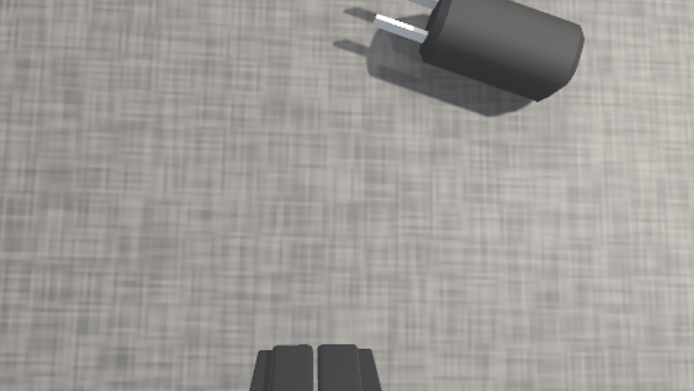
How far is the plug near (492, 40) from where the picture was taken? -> Estimated at 7.5 inches.
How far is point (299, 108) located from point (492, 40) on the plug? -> ~2.6 inches
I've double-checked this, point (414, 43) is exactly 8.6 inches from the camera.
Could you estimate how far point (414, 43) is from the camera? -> From what you told me, 8.6 inches.
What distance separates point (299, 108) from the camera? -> 8.3 inches from the camera.
